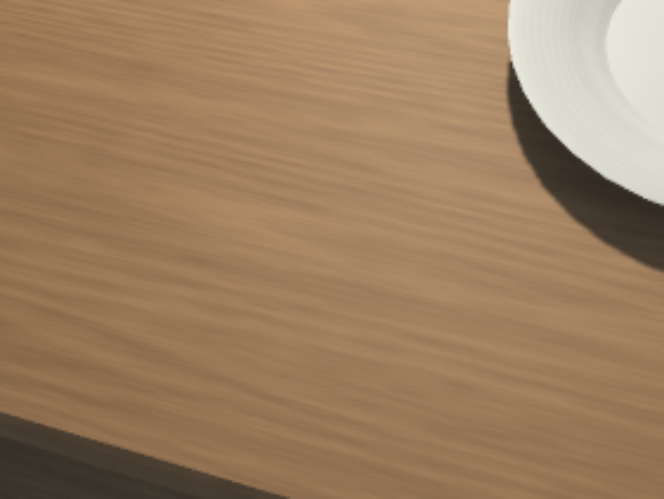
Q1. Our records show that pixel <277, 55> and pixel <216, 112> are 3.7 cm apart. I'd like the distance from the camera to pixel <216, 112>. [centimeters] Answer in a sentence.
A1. Relative to the camera, pixel <216, 112> sits at a depth of 35.4 cm.

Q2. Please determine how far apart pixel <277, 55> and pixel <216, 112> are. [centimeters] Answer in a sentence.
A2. Taking depth into account, pixel <277, 55> and pixel <216, 112> are 3.7 cm apart.

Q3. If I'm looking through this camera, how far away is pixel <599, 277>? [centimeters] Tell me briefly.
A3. The distance between the lens and pixel <599, 277> is 29.2 cm.

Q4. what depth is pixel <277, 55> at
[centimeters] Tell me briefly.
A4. The depth at pixel <277, 55> is 36.5 cm.

